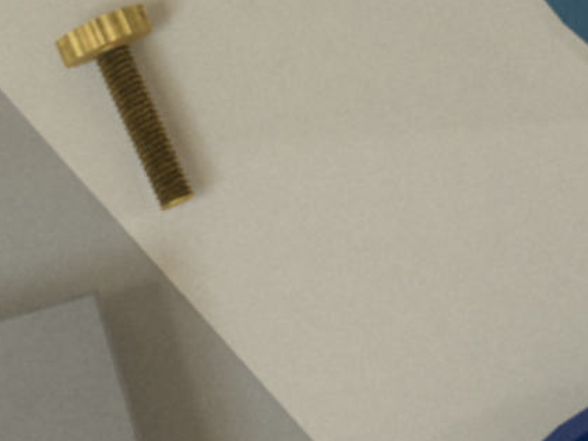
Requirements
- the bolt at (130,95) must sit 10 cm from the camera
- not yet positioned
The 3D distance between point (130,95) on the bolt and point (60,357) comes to 4.6 cm.
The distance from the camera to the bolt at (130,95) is 89 cm.
